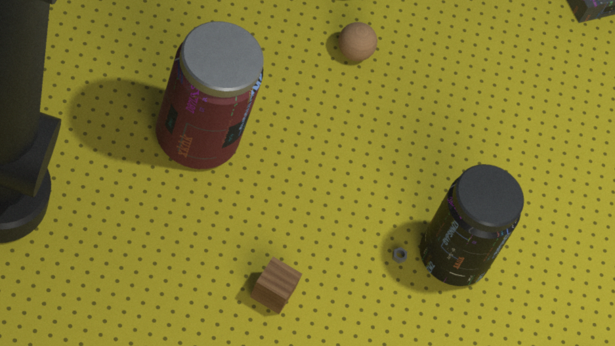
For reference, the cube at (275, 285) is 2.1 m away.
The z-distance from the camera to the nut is 2.2 m.
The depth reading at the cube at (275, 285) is 2.1 m.
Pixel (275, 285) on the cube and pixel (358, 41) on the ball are 0.35 m apart.
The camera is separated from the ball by 2.3 m.
